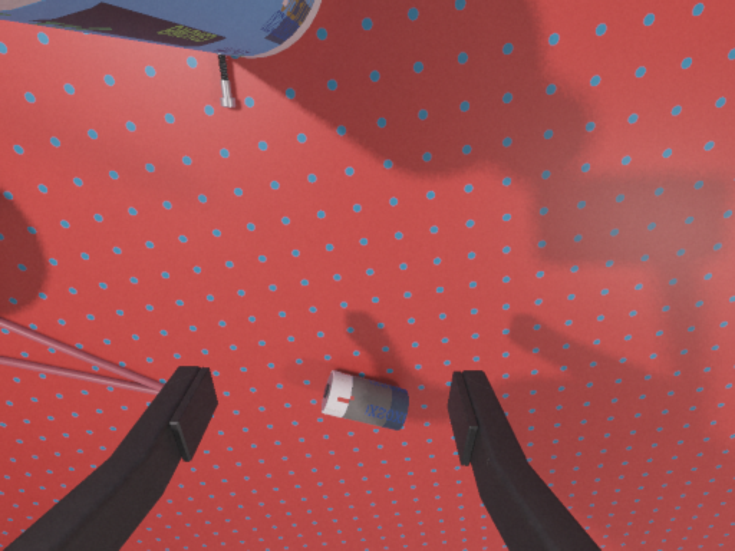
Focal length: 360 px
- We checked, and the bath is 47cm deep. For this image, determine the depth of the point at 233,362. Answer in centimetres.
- 23 centimeters
